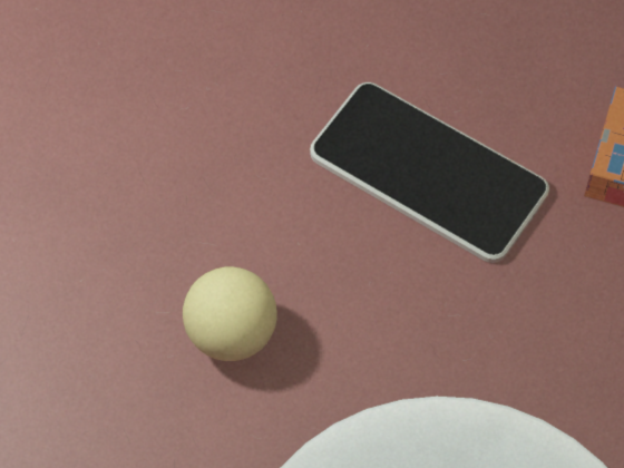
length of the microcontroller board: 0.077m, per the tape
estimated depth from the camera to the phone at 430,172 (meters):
1.155
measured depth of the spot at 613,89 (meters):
1.197
